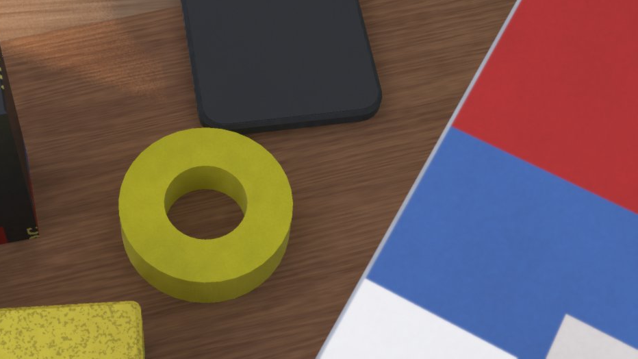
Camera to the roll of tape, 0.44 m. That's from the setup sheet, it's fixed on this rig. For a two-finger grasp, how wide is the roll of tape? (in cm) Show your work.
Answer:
Distance from the camera ≈ 44.0 cm (given)
Edges: (119, 215), (291, 215)
Size in pixels = 291 - 119 = 172 px
Focal length ≈ 1160 px
Real size = distance from the camera * size in pixels / focal length = 44.0 * 172 / 1160 = 6.5 cm
